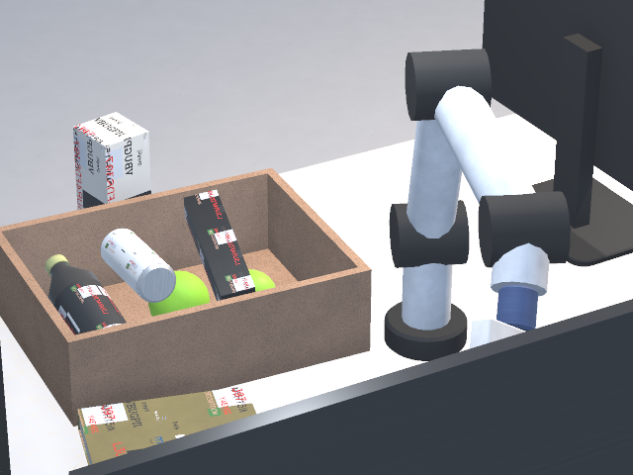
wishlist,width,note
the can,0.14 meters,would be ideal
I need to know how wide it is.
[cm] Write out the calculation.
Depth ≈ 274.9 cm
Edge pixels: (123, 280), (153, 250)
Apparent size = √((153 − 123)² + (280 − 250)²) = 42 px
Focal length ≈ 2180 px
True size = depth × apparent size ÷ focal length = 274.9 × 42 ÷ 2180 = 5.3 cm
